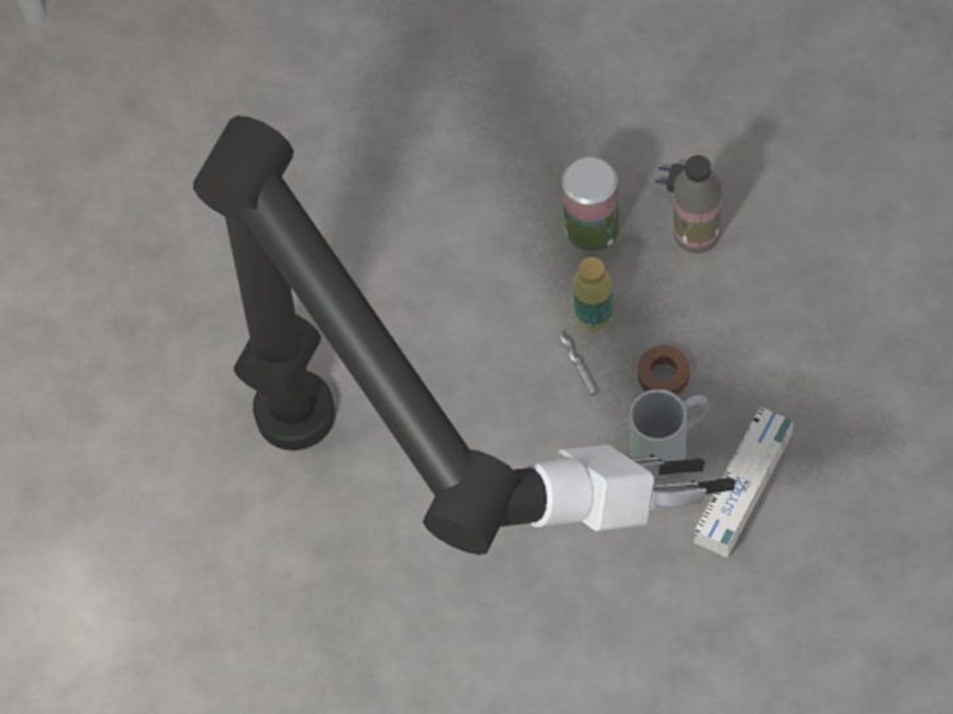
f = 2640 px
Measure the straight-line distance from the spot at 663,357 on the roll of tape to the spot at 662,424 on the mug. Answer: It comes to 0.3 ft.
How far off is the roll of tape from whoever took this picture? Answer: It's about 10.3 ft away.
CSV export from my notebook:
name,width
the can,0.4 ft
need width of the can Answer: The answer is 0.4 ft.
